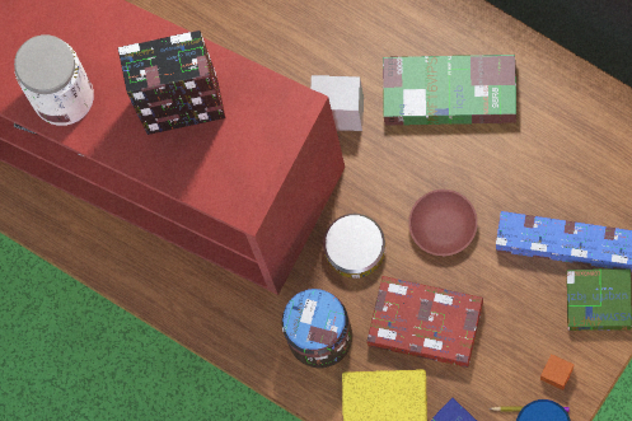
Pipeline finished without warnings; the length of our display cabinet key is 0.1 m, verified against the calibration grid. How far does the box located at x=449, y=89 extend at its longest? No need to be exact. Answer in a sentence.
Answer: Along its longest axis, the box located at x=449, y=89 measures 0.2 m.
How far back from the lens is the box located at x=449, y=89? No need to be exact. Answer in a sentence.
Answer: Relative to the camera, the box located at x=449, y=89 sits at a depth of 3.4 m.
